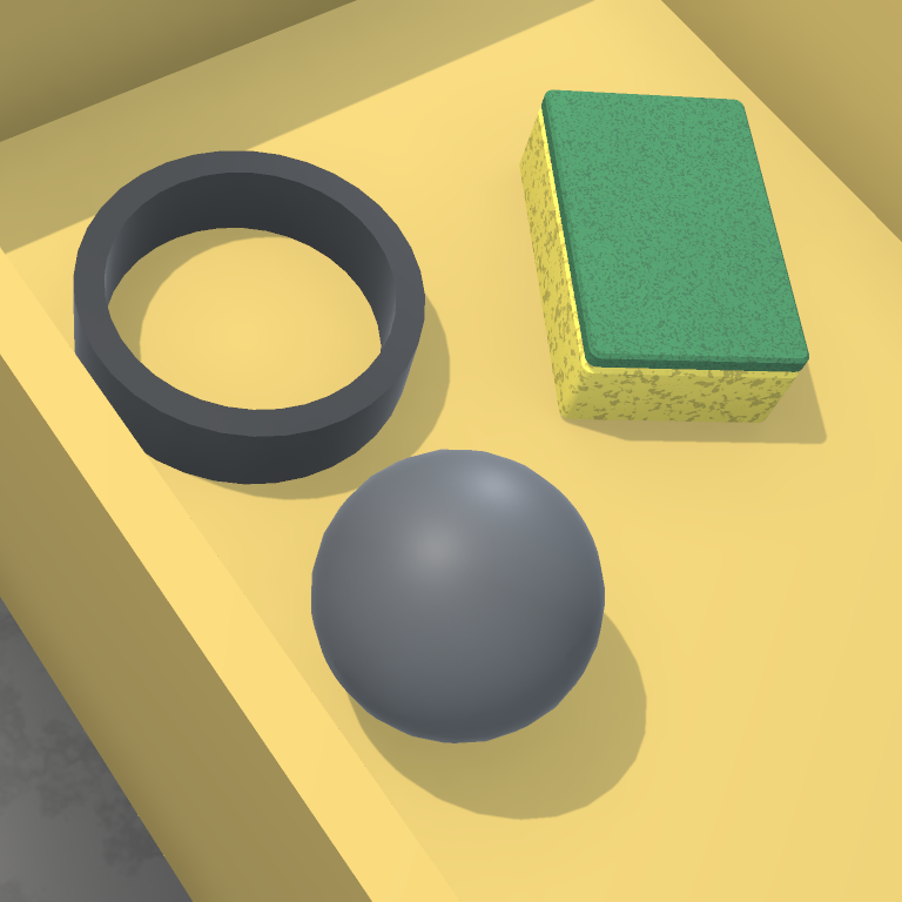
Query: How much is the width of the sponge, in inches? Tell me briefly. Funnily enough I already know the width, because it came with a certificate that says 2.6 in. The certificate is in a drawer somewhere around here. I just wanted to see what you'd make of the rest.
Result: You said it's 2.6 in.
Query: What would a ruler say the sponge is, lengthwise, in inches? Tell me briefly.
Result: 3.8 in end to end.
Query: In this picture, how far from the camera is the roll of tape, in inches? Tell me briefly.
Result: That's 16.9 in.
